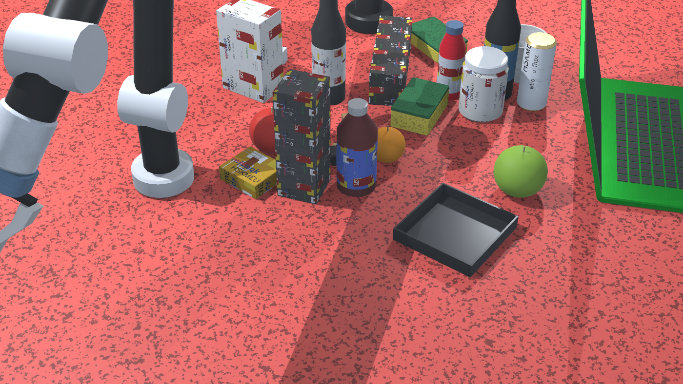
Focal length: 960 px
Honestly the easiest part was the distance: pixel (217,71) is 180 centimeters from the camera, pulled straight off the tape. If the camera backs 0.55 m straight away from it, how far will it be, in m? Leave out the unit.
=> 2.35
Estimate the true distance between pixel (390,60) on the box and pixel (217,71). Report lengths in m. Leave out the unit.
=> 0.33
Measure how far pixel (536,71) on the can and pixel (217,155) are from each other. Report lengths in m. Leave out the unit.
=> 0.56
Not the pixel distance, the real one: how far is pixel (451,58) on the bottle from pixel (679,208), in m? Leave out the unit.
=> 0.46
